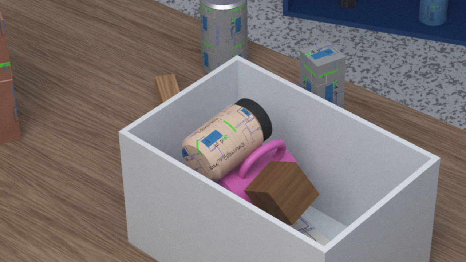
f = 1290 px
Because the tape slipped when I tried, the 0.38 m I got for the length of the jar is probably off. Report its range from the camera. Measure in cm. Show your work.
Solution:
Physical size ≈ 10.7 cm
Edge pixels: (190, 168), (264, 109)
Size in the image = sqrt((264 - 190)^2 + (168 - 109)^2) = 95 px
Depth = focal length * physical size / size in the image = 1290 * 10.7 / 95 = 145.3 cm
